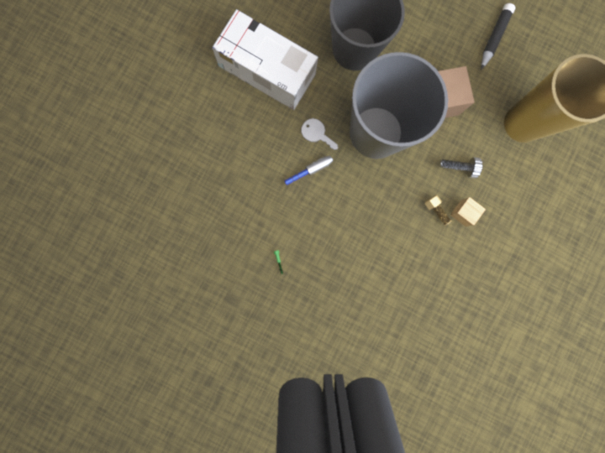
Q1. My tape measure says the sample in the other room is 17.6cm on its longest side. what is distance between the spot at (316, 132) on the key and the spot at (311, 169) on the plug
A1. ~4.6cm

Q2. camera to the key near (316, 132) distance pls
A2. ~49.1cm

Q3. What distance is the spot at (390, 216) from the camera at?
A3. ~49cm

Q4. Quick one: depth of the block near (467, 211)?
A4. ~47.1cm

